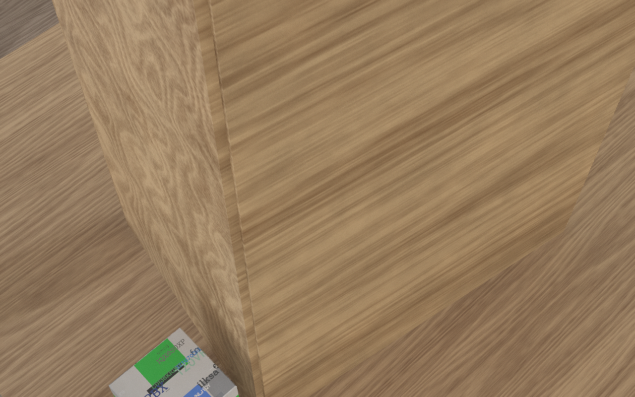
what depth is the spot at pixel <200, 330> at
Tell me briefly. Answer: Depth: 89.6 cm.
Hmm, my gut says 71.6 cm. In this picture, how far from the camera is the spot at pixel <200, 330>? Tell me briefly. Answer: 89.6 cm.
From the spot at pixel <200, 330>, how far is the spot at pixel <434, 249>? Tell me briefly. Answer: Around 25.4 cm, point to point.
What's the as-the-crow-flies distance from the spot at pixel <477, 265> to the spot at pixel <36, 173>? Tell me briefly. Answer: Close to 48 cm.
